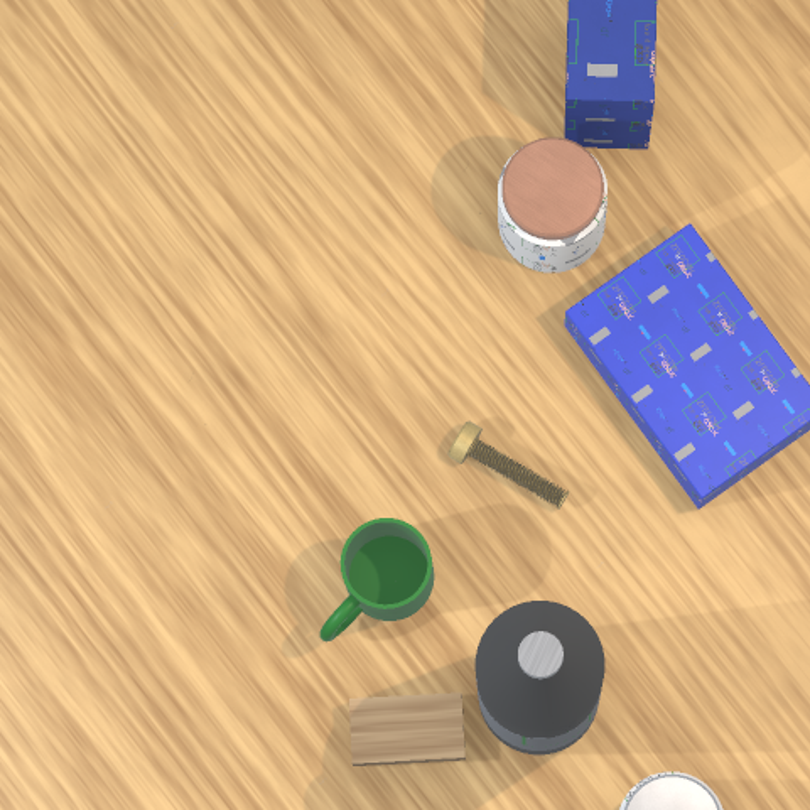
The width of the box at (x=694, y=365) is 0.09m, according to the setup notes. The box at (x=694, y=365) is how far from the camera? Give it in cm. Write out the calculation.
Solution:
True size ≈ 9.0 cm (given)
Endpoints: (630, 412), (760, 317)
Size in pixels = sqrt((760 - 630)^2 + (412 - 317)^2) = 161 px
Focal length ≈ 4420 px
Depth = focal length * true size / size in pixels = 4420 * 9.0 / 161 = 247.1 cm
